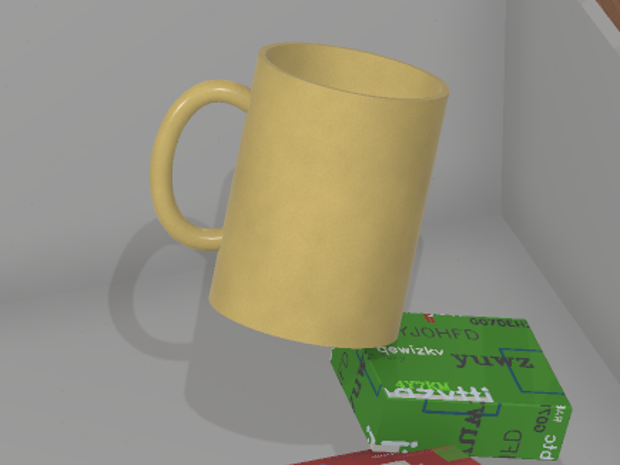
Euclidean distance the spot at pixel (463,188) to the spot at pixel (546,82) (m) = 0.1
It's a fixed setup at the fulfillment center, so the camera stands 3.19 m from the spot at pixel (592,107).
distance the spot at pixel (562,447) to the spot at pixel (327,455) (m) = 0.12
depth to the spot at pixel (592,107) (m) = 3.19
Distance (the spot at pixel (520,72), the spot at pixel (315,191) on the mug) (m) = 0.32
